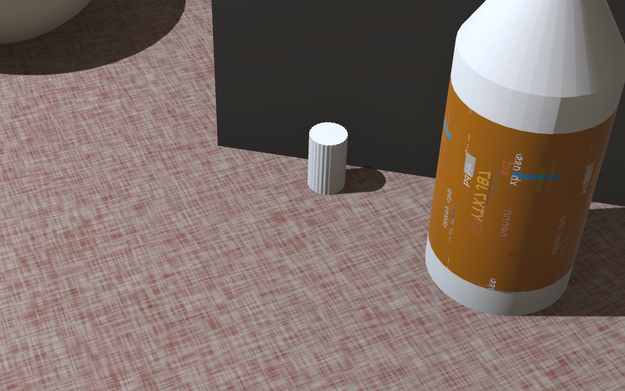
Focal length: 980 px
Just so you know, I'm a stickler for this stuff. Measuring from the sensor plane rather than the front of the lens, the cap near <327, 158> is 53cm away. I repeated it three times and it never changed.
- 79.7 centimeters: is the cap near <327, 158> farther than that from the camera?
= No.
